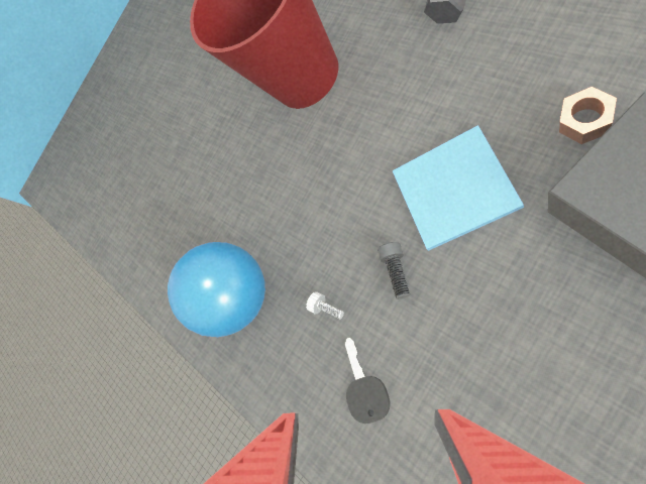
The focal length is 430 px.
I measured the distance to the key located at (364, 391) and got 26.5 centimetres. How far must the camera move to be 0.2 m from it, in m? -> 0.065 m
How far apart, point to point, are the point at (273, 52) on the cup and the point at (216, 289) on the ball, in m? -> 0.157 m
